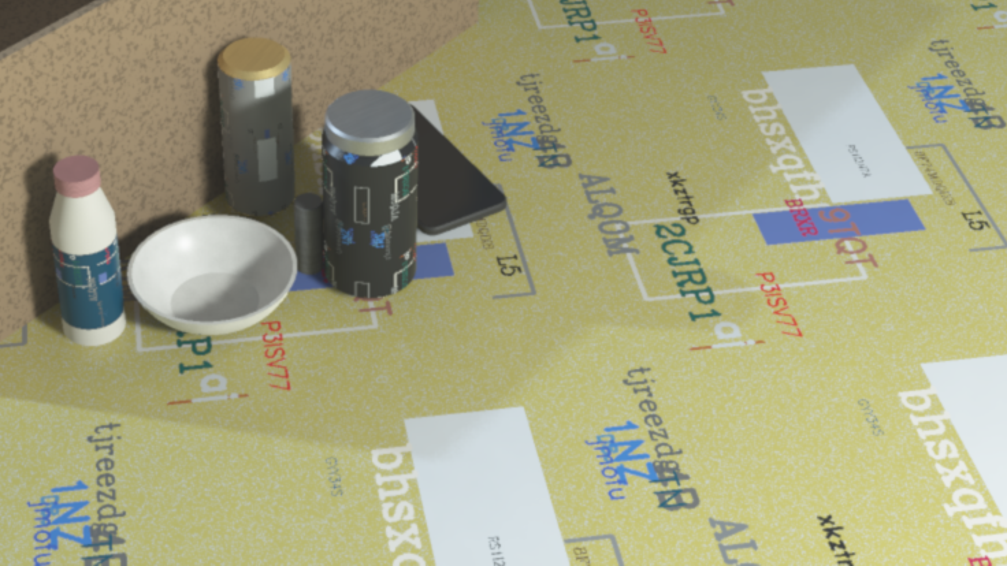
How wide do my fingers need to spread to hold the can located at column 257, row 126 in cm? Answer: 5 centimeters.
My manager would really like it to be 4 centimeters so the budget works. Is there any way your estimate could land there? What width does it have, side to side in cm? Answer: 5 centimeters.
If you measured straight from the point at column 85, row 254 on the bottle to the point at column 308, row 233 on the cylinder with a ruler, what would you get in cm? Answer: 17 centimeters.
